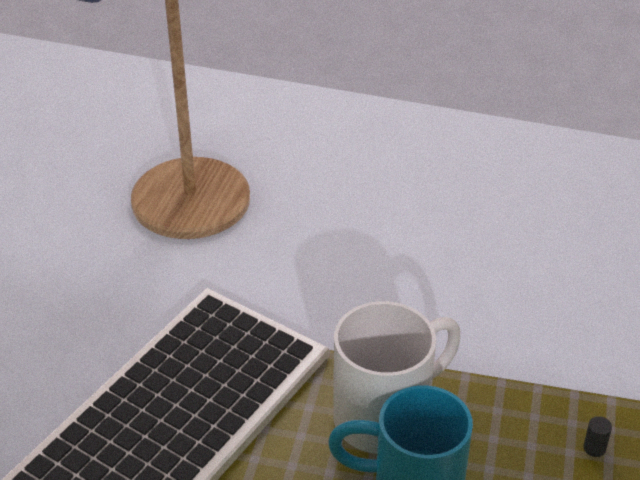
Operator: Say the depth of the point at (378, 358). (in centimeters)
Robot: Measured from the camera, the point at (378, 358) is 93.6 cm away.
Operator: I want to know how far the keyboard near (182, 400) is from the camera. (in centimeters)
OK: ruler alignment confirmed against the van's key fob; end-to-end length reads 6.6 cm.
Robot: Seen from the camera, the keyboard near (182, 400) lies at a depth of 92 cm.
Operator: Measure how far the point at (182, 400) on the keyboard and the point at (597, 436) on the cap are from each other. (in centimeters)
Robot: The point at (182, 400) on the keyboard and the point at (597, 436) on the cap are 32.5 cm apart.
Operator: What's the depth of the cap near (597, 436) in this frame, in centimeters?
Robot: Along the camera's viewing axis, the cap near (597, 436) is 88.2 cm out.
